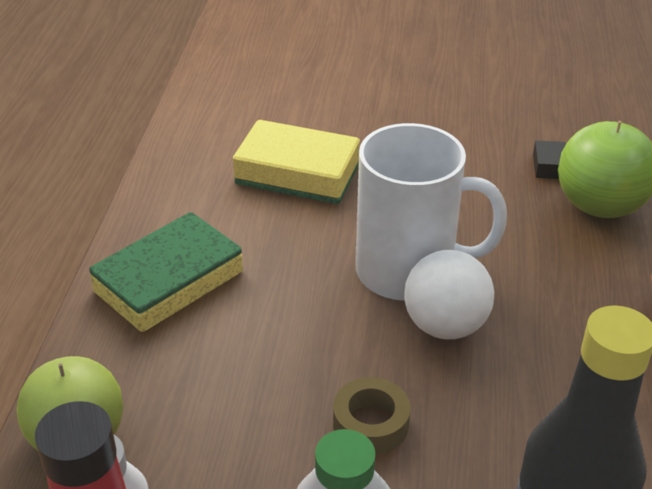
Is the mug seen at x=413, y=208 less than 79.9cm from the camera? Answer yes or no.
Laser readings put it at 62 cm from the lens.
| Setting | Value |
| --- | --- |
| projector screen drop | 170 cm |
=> Yes
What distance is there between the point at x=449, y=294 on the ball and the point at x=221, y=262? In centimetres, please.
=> 15.8
